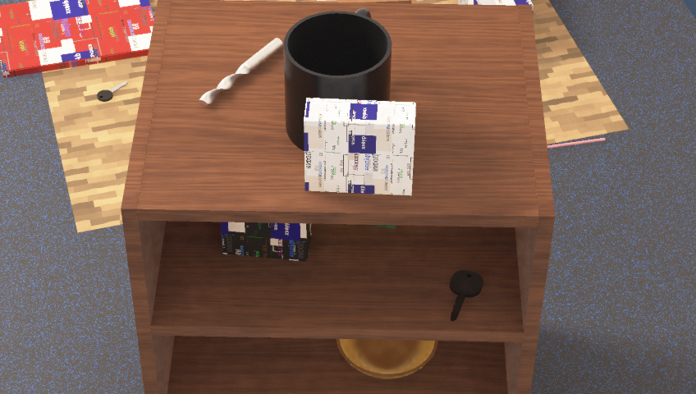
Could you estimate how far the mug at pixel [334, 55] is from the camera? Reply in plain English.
The distance between the lens and the mug at pixel [334, 55] is 1258 millimetres.
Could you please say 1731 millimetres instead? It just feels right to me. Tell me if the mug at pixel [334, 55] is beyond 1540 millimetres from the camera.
no
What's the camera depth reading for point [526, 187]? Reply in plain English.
Along the camera's viewing axis, point [526, 187] is 1206 millimetres out.
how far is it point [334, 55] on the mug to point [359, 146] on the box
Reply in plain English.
The vector from point [334, 55] on the mug to point [359, 146] on the box has a length of 121 millimetres.
